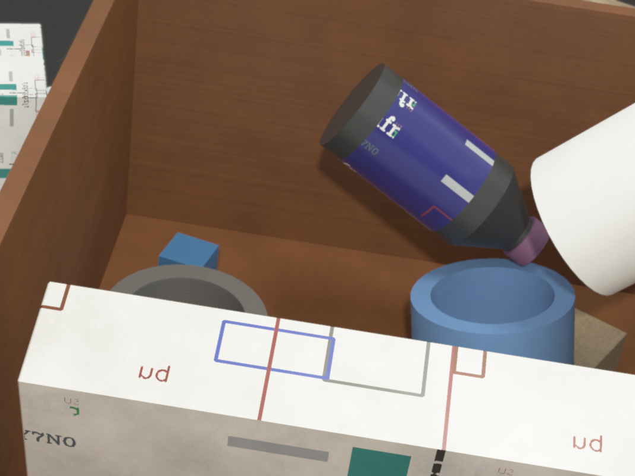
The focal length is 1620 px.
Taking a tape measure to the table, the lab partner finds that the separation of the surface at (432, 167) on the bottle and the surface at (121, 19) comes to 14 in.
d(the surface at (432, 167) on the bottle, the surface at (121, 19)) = 14 in
